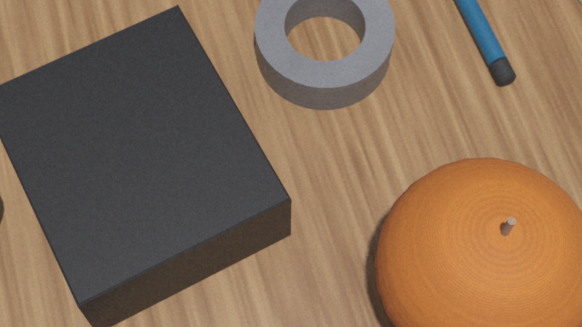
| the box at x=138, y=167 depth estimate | 34 cm |
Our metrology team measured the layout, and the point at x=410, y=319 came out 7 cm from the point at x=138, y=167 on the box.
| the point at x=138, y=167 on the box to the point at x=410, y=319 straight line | 7 cm |
